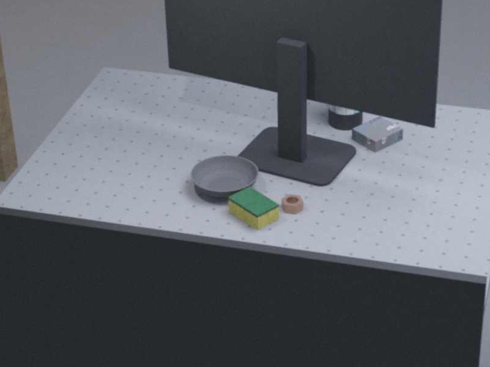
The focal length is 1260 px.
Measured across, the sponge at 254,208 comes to 0.07 m.
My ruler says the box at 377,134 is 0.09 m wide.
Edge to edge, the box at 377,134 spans 0.09 m.
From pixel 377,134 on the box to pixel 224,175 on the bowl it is 0.34 m.
